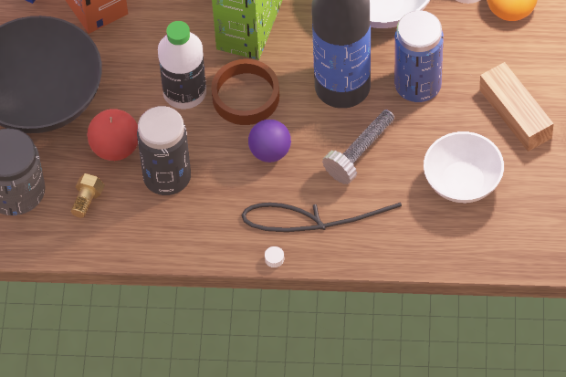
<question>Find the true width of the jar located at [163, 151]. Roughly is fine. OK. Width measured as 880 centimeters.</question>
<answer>I think there's been a mix-up: it looks like 6 centimeters, not 880 centimeters.</answer>
